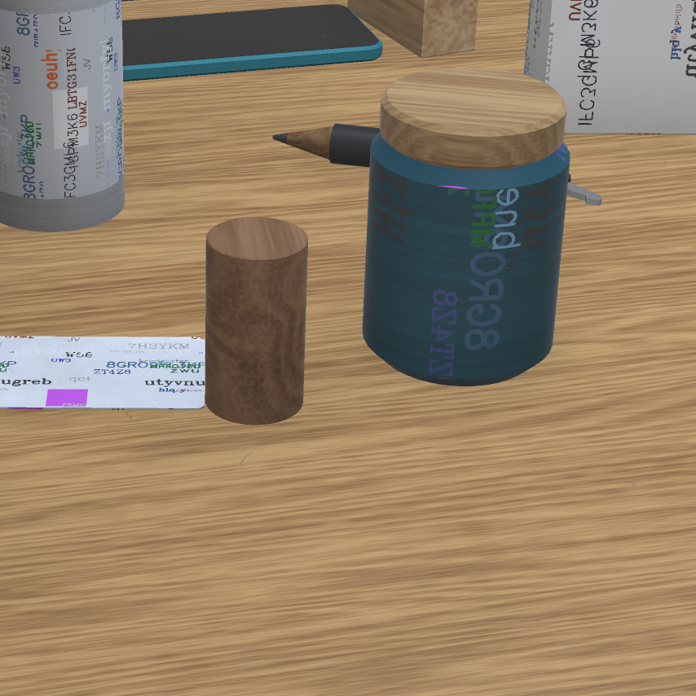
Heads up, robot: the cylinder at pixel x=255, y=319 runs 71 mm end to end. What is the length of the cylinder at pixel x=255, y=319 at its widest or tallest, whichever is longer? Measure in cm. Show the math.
True size = 7.1 cm, as given
No estimate is needed, so the answer is 7.1 cm.
